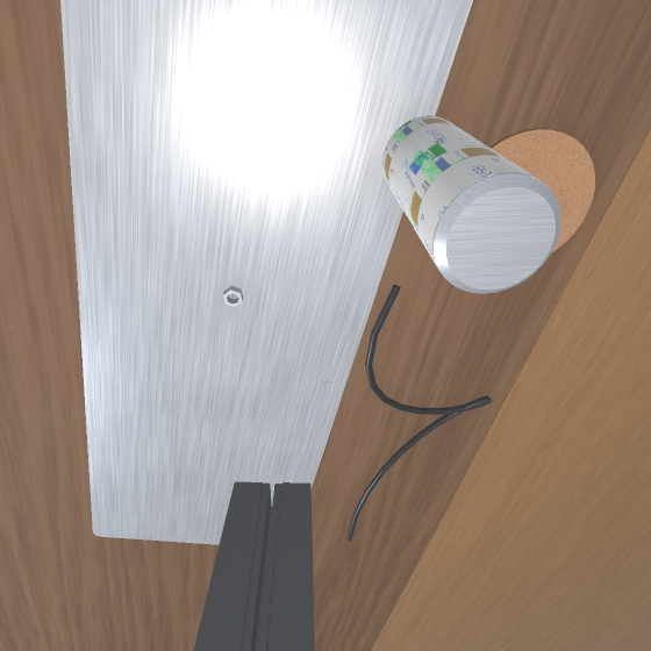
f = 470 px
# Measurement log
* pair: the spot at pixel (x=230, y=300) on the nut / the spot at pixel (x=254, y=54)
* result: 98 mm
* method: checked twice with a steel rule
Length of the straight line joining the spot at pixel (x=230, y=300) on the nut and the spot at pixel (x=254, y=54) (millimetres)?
98 mm
